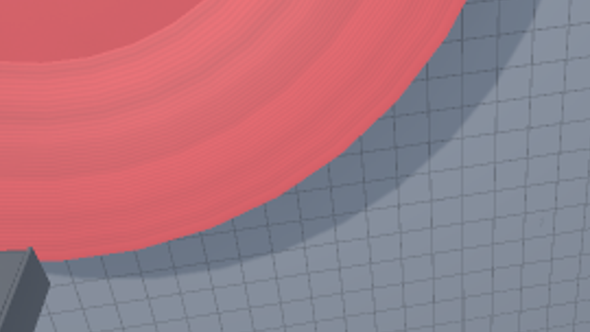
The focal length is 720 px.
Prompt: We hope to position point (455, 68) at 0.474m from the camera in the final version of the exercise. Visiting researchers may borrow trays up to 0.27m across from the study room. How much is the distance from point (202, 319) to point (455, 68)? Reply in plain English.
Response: Straight line: 0.124m.

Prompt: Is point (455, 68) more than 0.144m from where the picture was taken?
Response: yes

